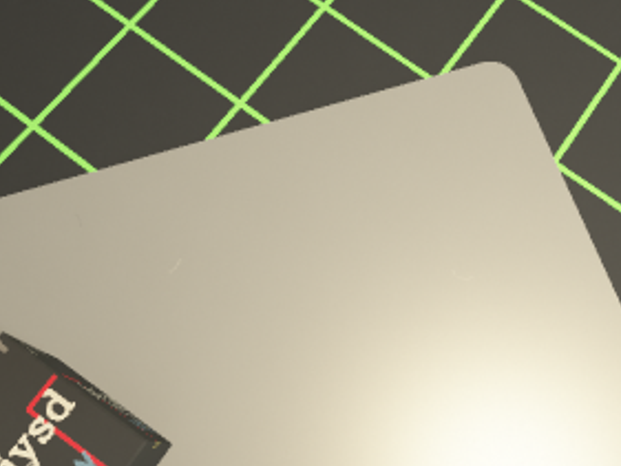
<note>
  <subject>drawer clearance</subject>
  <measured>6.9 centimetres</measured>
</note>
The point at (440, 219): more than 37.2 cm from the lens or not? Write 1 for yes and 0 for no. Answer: 0
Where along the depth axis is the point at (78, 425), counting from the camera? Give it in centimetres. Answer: 20.8 cm
